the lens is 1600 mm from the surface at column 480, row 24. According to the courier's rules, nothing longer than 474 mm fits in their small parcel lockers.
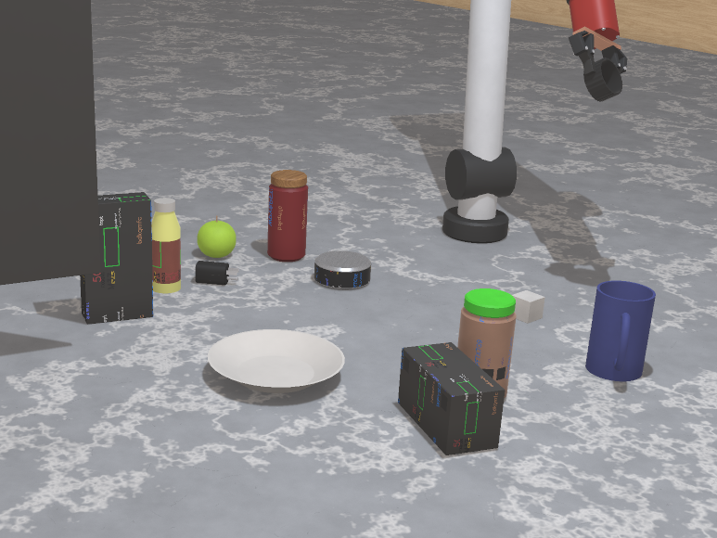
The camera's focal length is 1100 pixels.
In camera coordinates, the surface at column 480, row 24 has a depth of 1600 mm.
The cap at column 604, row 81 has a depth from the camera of 1335 mm.
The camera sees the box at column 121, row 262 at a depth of 1296 mm.
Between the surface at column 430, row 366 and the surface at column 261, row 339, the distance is 243 mm.
